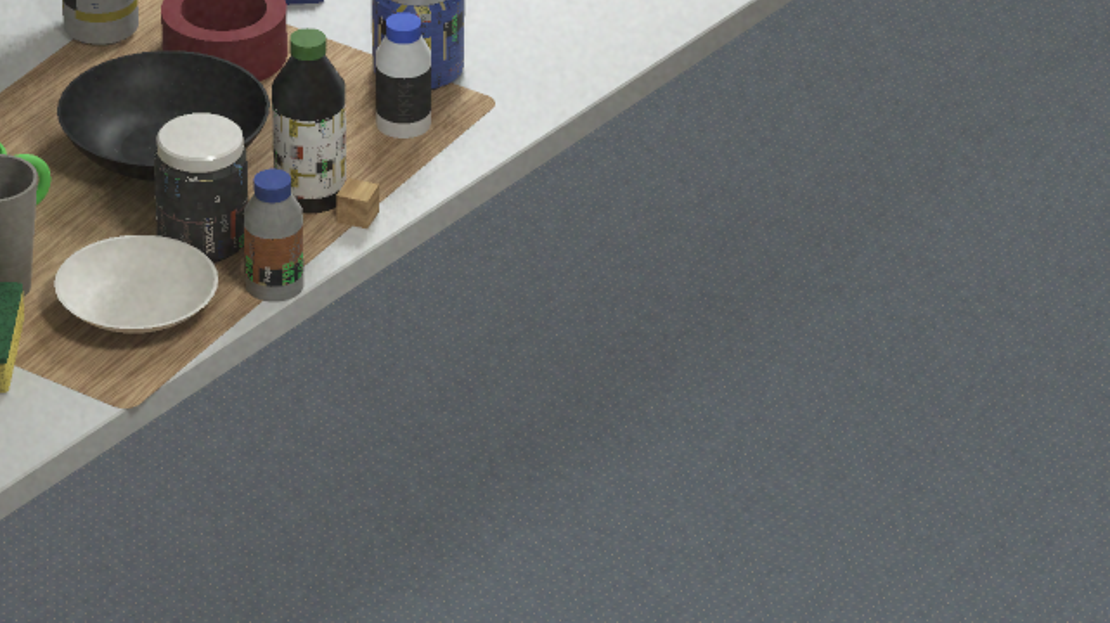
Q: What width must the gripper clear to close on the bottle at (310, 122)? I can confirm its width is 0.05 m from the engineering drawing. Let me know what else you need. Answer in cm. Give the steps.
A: Physical size = 5.0 cm (given)
So the width is 5.0 cm.
